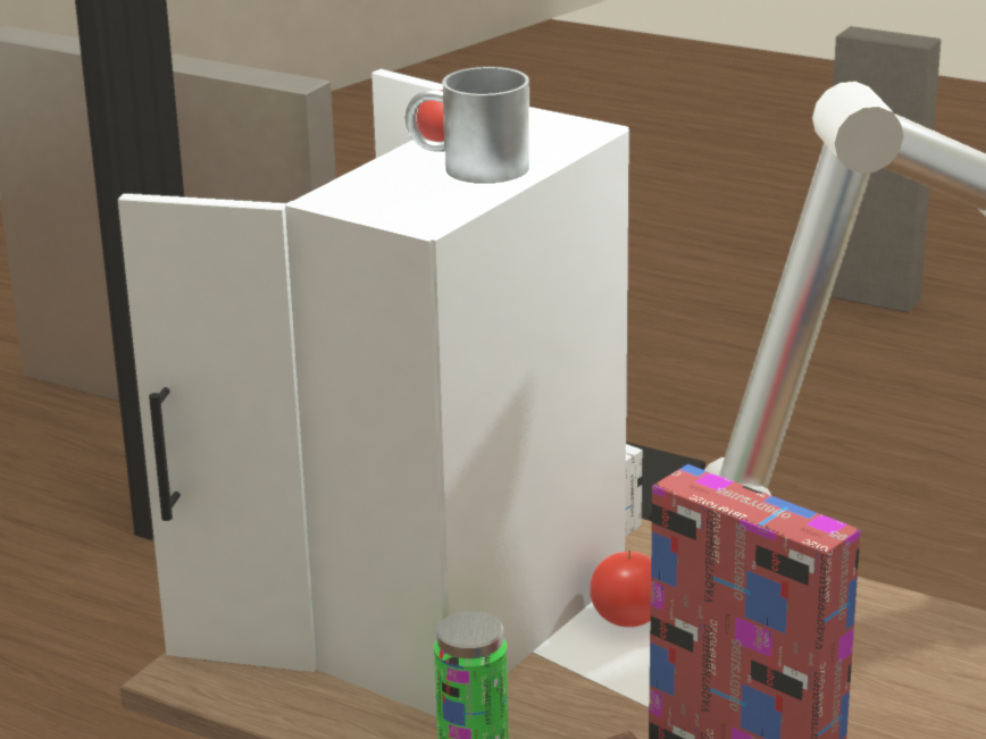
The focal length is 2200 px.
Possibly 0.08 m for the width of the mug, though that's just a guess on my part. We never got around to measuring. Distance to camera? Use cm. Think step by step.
Physical size: about 11.7 cm
Edge pixels: (407, 126), (528, 124)
Size in the image = sqrt((528 - 407)^2 + (126 - 124)^2) = 121 px
Depth = focal length * physical size / size in the image = 2200 * 11.7 / 121 = 212.7 cm
